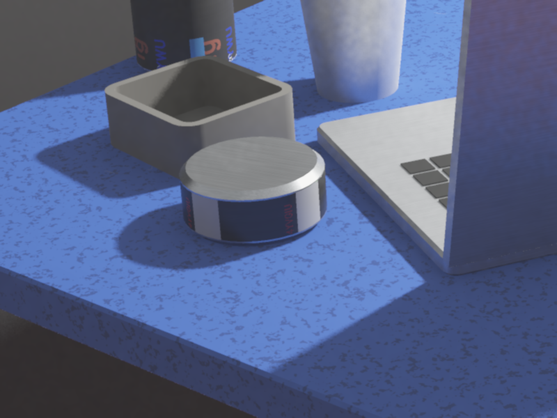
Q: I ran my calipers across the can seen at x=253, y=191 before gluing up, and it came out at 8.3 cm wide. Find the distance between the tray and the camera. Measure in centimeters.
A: 113.8 centimetres
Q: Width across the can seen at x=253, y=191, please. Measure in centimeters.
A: 8.3 centimetres
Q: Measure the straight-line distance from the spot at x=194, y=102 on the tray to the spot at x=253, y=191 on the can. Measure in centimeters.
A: 21.4 centimetres
